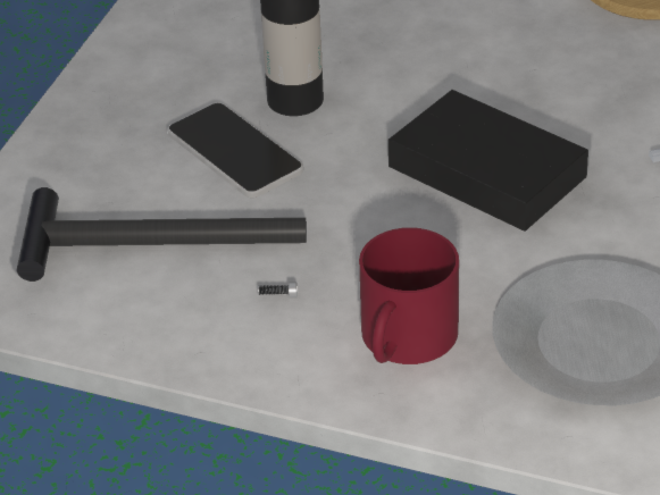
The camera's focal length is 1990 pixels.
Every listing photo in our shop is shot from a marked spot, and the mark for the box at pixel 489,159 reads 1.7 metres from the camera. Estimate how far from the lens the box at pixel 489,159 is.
It's 1.7 metres.
